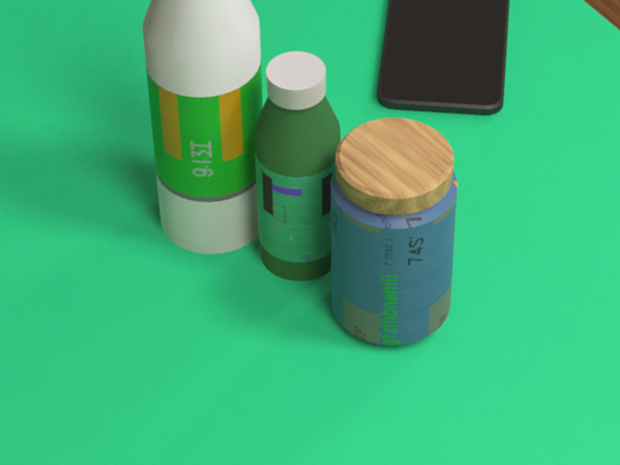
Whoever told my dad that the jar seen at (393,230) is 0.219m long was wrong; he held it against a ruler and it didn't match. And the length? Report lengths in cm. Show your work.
Distance from the camera ~ 96.4 cm
Endpoints: (394, 118), (394, 344)
Size in pixels = 344 - 118 = 226 px
Focal length ~ 1890 px
Actual size = distance from the camera * size in pixels / focal length = 96.4 * 226 / 1890 = 11.5 cm
